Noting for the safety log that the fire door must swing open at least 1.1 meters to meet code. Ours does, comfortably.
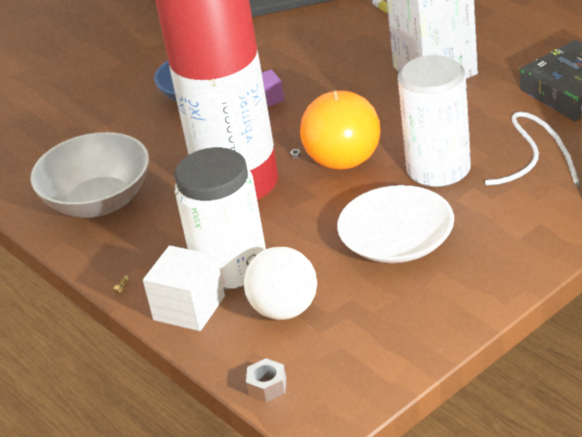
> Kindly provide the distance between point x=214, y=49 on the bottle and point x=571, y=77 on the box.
roughly 0.41 meters
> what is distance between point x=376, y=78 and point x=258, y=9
roughly 0.22 meters
